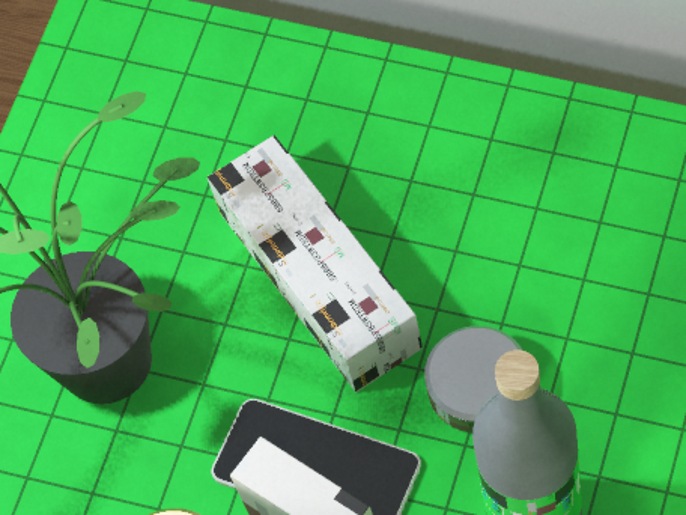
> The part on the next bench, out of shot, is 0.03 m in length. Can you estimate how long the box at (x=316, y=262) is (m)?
0.22 m
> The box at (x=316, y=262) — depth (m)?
1.75 m
